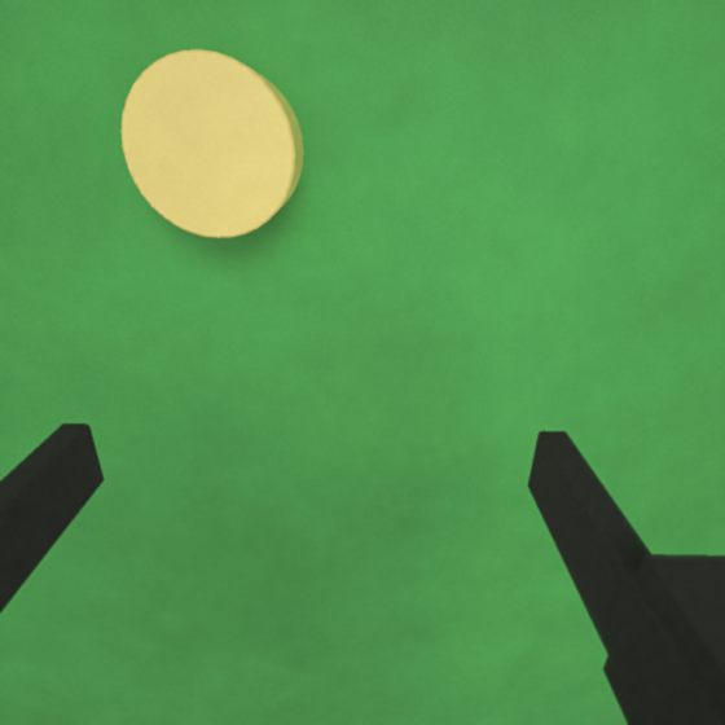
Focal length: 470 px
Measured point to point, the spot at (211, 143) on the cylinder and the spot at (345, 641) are 0.26 m apart.
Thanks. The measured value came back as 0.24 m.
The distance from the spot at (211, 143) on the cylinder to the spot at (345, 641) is 0.24 m.
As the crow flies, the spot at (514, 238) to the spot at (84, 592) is 0.25 m.
